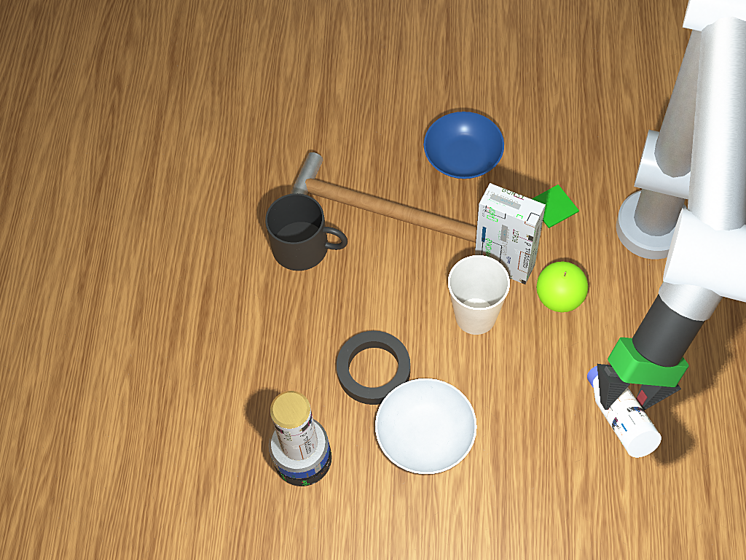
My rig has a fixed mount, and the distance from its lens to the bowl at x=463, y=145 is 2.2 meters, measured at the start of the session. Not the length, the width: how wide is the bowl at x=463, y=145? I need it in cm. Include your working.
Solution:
Depth ≈ 220.0 cm (your figure)
Opposite edges: (424, 145), (503, 145)
Span in pixels = 503 - 424 = 79 px
Focal length ≈ 1180 px
True span = depth * span in pixels / focal length = 220.0 * 79 / 1180 = 14.7 cm
